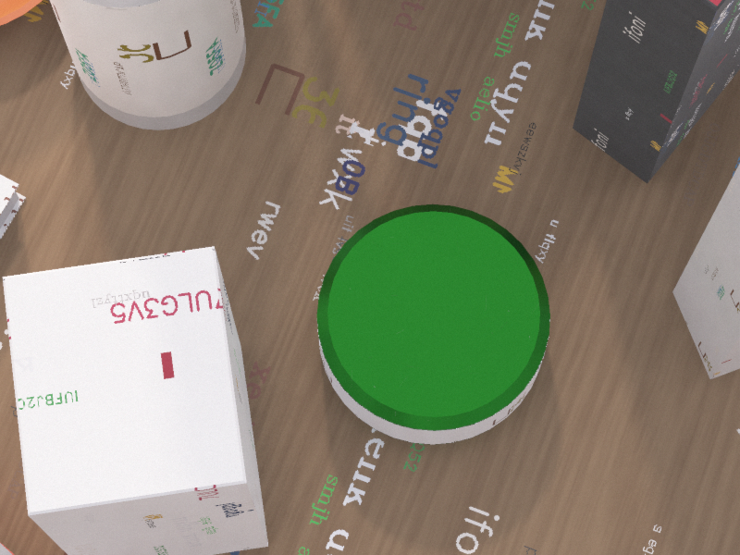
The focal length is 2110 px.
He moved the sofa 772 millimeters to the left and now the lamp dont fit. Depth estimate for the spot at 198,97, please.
797 millimeters

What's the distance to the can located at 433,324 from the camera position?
762 millimeters

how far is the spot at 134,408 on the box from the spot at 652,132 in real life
229 millimeters

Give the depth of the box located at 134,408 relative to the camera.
650 millimeters

